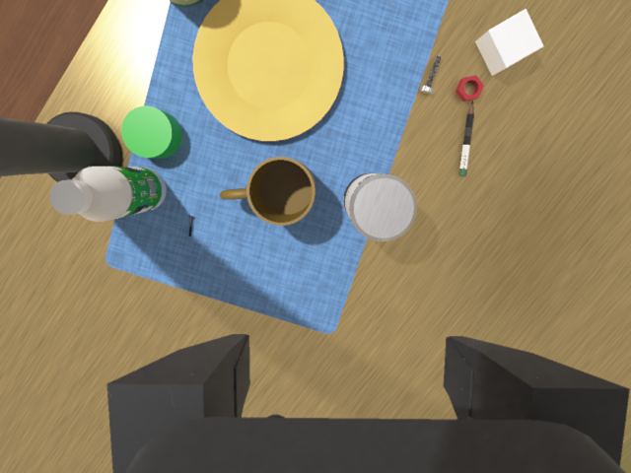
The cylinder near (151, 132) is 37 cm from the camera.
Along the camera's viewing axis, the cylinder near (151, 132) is 37 cm out.
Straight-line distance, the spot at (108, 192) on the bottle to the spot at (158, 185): 8 cm.
